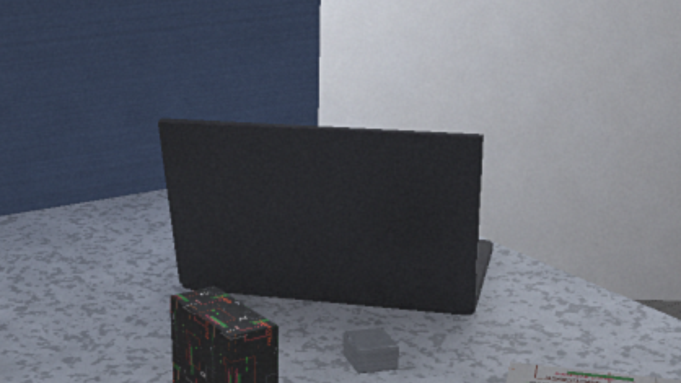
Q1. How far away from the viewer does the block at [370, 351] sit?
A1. That's 110.9 centimeters.

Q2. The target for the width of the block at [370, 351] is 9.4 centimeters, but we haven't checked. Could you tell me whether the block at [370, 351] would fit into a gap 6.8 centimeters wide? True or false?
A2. True

